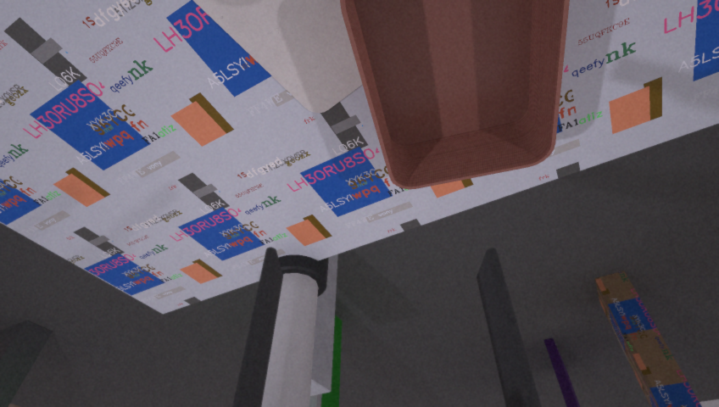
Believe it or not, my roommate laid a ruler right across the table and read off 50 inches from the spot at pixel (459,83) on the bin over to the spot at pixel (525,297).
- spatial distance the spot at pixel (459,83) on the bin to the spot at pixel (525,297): 50 inches
